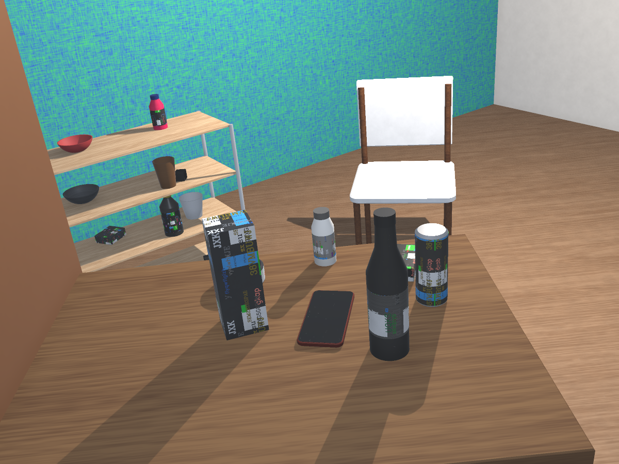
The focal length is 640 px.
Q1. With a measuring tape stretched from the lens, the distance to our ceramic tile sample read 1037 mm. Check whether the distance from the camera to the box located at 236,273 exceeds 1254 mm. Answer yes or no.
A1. No

